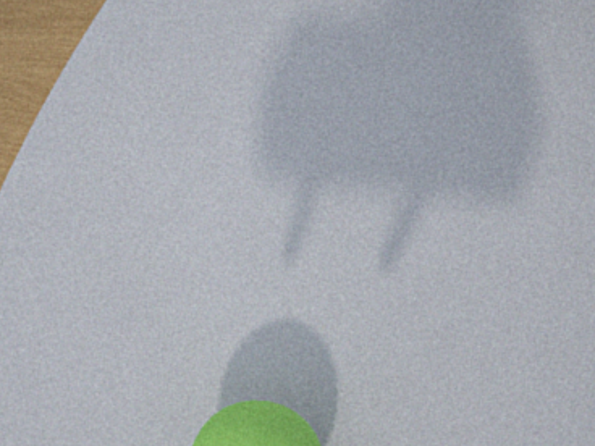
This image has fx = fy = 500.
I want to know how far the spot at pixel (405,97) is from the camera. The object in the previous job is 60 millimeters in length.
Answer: Estimated at 238 millimeters.
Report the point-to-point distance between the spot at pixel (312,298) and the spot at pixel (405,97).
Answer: It's about 109 millimeters.
